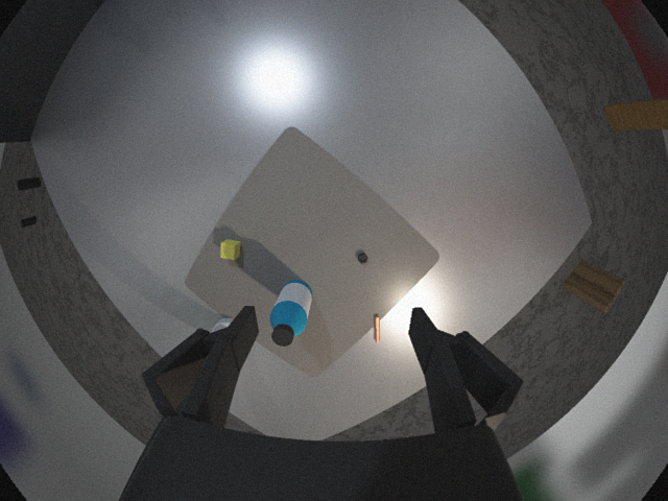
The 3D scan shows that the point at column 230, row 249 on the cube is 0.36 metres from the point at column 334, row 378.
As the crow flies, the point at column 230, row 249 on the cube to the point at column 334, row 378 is 0.36 metres.
